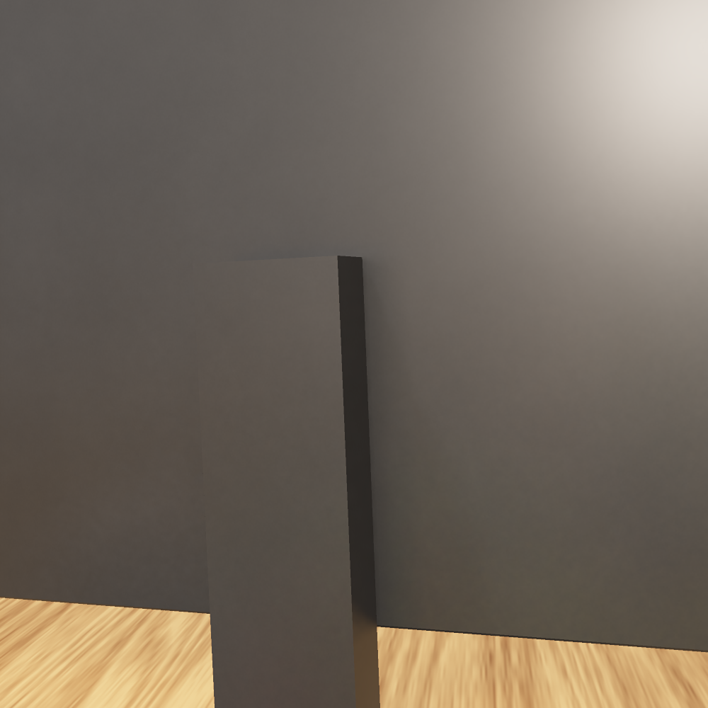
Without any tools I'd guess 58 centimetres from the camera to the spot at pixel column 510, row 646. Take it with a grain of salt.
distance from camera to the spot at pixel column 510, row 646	76.6 centimetres
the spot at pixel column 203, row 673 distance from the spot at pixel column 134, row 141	46 centimetres
